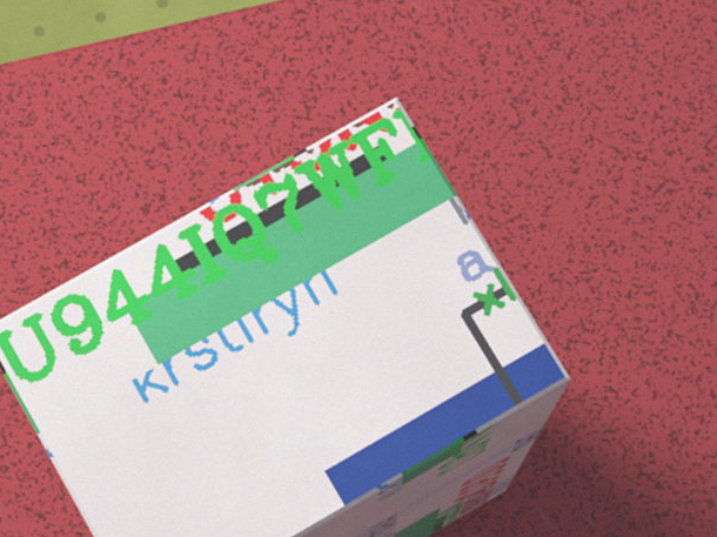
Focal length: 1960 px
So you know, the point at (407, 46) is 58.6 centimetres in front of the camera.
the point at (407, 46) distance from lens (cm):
58.6
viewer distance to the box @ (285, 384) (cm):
37.7
